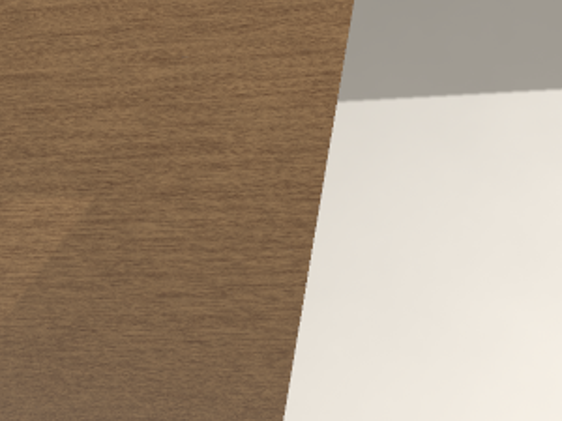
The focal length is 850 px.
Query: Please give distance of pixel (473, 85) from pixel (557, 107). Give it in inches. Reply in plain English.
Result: From pixel (473, 85) to pixel (557, 107) it is 3.1 in.
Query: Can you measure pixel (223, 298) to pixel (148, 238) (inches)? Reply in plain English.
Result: The direct distance between pixel (223, 298) and pixel (148, 238) works out to 12.9 in.
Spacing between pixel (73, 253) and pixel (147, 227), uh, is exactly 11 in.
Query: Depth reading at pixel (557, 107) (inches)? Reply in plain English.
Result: The depth of pixel (557, 107) is 27 in.
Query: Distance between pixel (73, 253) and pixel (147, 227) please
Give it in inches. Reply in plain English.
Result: Measured in 3D, the distance from pixel (73, 253) to pixel (147, 227) is 11 in.
